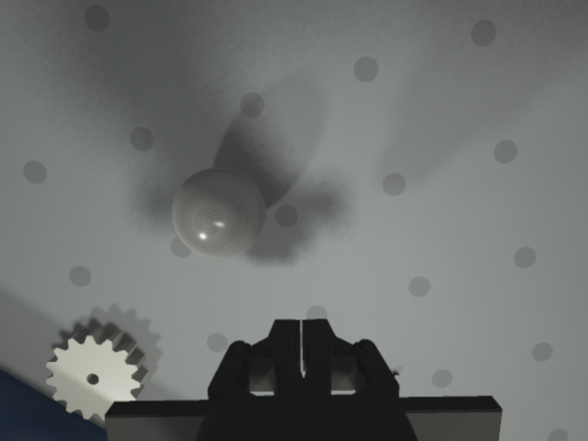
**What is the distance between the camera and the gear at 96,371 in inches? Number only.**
7.6

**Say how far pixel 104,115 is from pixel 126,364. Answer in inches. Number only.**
5.2

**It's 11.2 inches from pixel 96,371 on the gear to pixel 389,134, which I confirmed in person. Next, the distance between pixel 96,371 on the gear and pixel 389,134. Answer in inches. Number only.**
11.2

